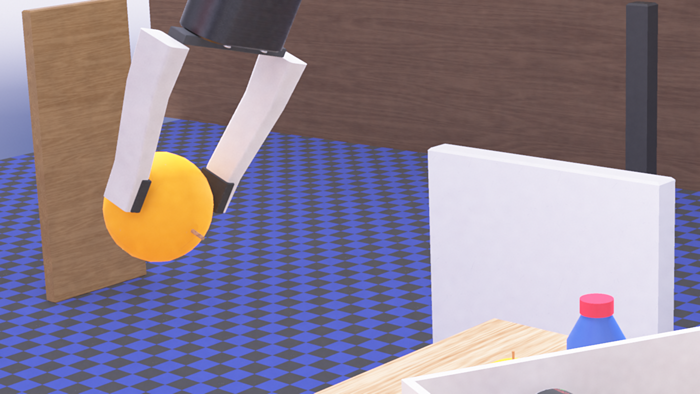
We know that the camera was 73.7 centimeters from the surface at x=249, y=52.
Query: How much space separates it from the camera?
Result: 73.7 centimeters
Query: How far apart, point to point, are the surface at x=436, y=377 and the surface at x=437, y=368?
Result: about 27.5 centimeters
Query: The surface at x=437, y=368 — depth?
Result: about 122 centimeters
